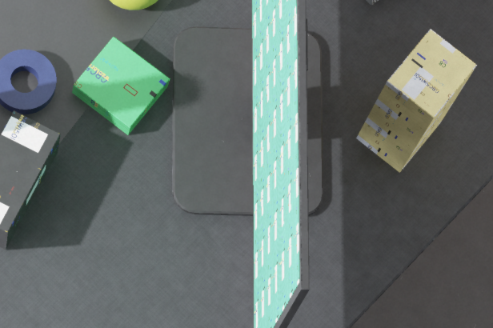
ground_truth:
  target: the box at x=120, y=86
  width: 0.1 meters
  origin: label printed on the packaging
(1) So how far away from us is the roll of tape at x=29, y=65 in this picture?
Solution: 3.59 meters
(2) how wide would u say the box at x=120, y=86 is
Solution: 0.1 meters
